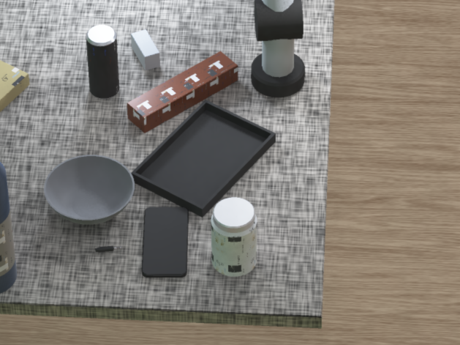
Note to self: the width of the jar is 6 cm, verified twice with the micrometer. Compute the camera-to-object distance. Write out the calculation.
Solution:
Real size = 6.0 cm (as stated)
Endpoints: (211, 237), (256, 237)
Apparent size = 256 - 211 = 45 px
Focal length ≈ 2210 px
Depth = focal length * real size / apparent size = 2210 * 6.0 / 45 = 294.7 cm
